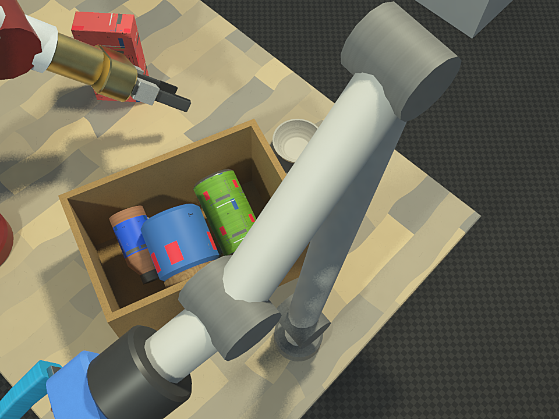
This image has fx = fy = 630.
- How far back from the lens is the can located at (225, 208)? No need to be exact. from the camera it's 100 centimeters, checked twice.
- 100 centimeters
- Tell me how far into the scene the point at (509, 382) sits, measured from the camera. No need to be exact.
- 181 centimeters
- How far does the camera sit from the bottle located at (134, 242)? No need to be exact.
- 98 centimeters
